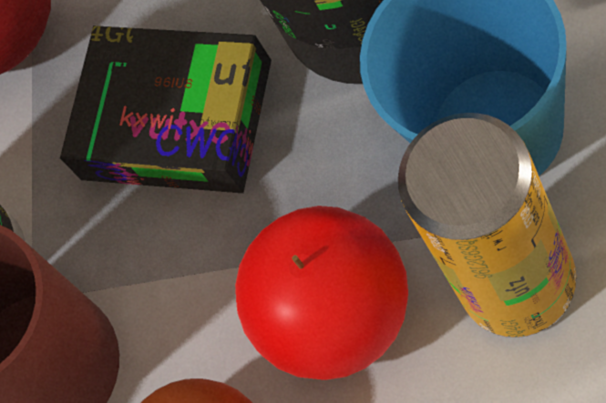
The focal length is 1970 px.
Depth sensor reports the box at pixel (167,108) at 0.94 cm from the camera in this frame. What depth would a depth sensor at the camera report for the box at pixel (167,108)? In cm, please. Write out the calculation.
0.94 cm can't be right, so I'll go by the picture.
Physical size ≈ 8.9 cm
Edge pixels: (74, 100), (259, 115)
Apparent size = √((259 − 74)² + (115 − 100)²) = 186 px
Depth = focal length × physical size / apparent size = 1970 × 8.9 / 186 = 94.3 cm
